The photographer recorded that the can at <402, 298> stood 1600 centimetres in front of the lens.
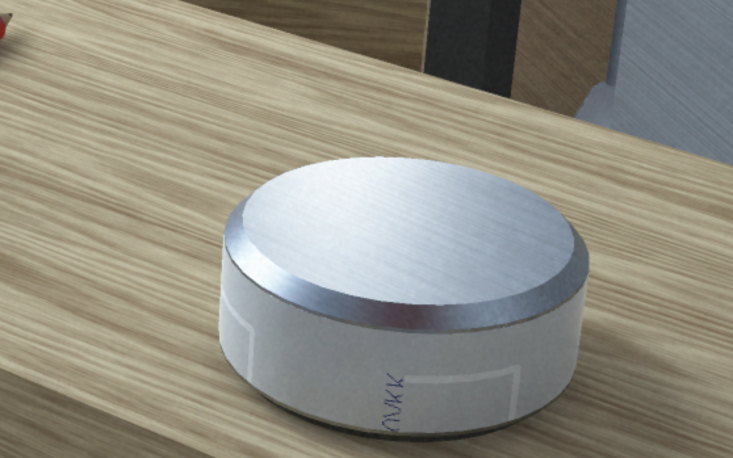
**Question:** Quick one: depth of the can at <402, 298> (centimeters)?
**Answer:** I think there's been a mix-up: it looks like 49.3 centimetres, not 1600 centimetres.

